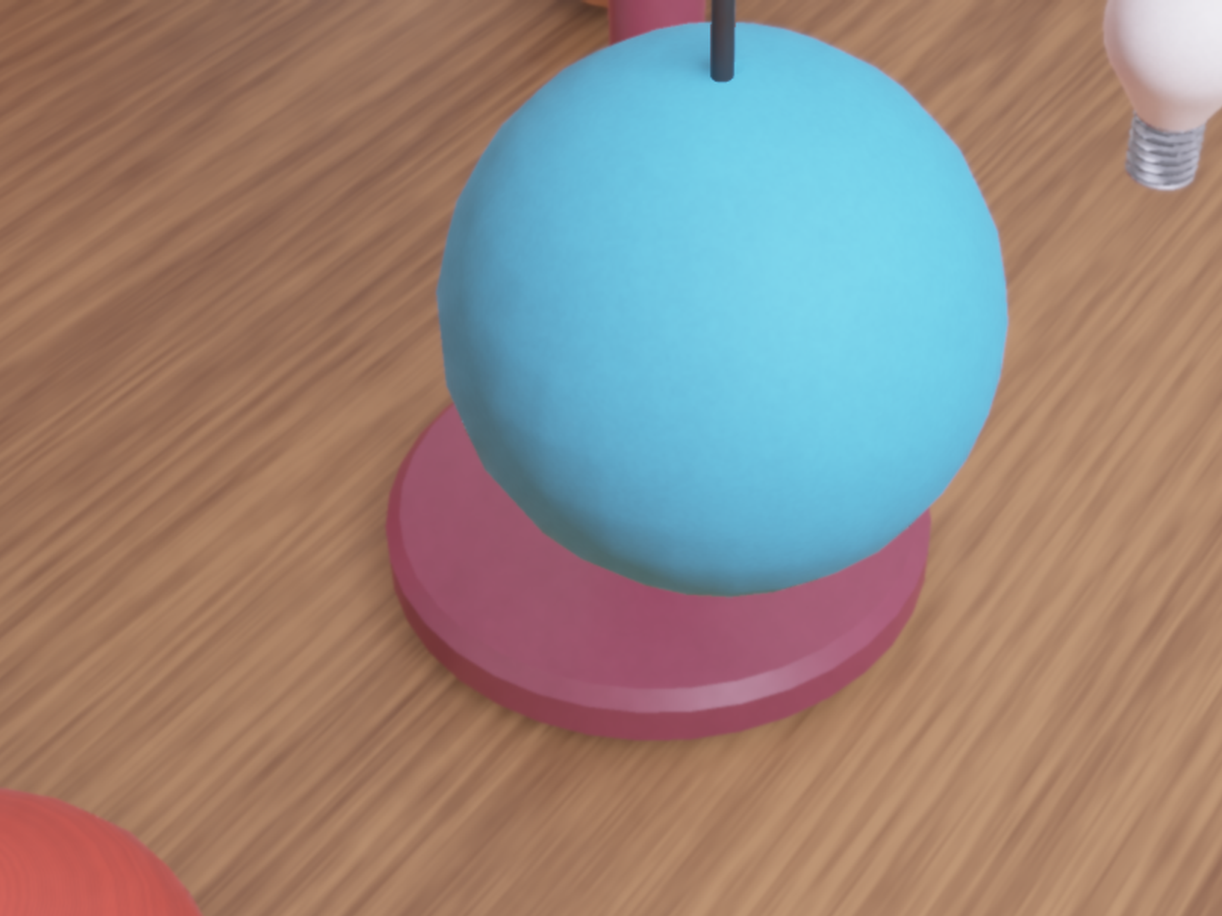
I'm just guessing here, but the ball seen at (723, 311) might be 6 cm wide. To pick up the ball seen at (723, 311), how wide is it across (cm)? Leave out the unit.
6.3
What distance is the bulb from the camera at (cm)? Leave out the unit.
31.9
